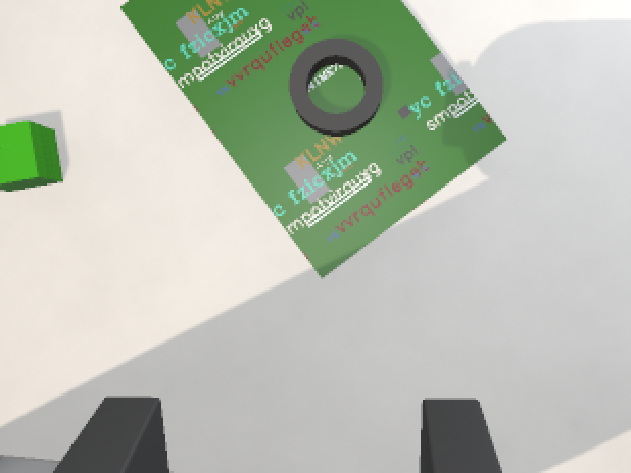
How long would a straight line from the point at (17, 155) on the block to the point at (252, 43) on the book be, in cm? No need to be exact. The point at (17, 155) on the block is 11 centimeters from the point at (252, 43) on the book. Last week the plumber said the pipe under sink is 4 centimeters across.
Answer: 11
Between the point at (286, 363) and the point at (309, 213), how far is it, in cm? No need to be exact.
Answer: 7
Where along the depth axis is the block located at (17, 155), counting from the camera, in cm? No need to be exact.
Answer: 28
